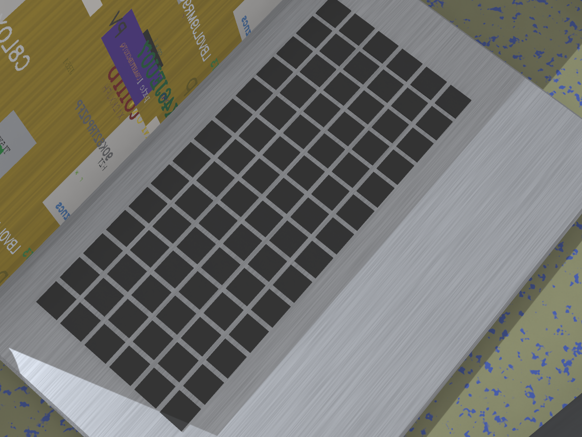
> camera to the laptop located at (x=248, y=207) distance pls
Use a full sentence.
The distance from the camera to the laptop located at (x=248, y=207) is 0.591 metres.
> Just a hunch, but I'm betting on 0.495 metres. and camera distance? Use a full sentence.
The range from the camera to the laptop located at (x=248, y=207) is 0.591 metres.
